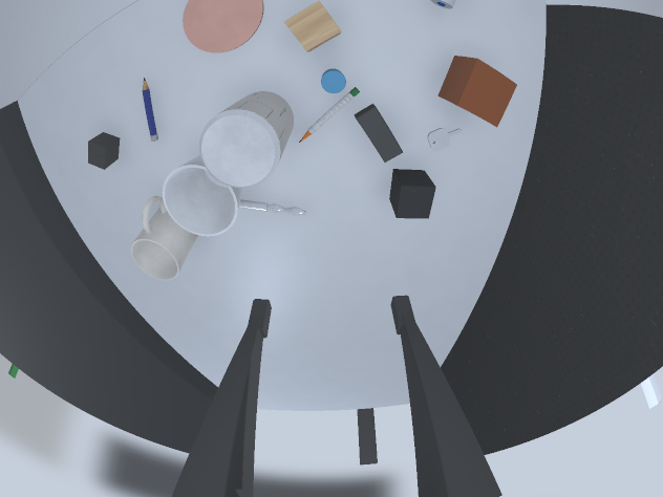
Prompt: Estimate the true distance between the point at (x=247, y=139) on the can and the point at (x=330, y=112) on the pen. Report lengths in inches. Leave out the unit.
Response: 4.9

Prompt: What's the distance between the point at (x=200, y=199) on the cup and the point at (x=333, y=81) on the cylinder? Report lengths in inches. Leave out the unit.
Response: 8.4

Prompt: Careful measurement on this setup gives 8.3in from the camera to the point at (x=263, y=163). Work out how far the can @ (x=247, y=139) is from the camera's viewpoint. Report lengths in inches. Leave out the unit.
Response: 7.7

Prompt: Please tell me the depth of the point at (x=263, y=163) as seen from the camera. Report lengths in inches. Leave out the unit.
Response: 8.3

